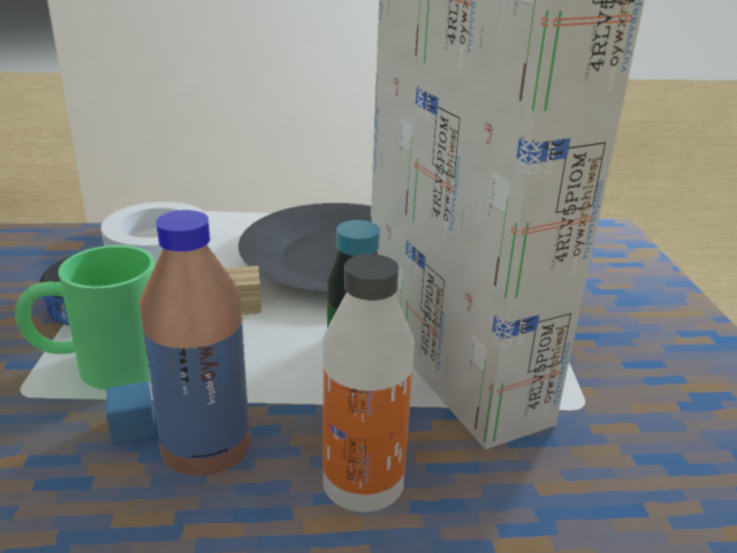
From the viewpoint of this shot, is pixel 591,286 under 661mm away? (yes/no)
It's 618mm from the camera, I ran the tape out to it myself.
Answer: Yes.
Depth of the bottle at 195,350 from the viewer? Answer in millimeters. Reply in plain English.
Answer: The bottle at 195,350 sits 366mm from the camera.
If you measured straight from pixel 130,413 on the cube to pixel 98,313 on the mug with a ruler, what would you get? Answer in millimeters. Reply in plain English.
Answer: Pixel 130,413 on the cube and pixel 98,313 on the mug are 68mm apart.
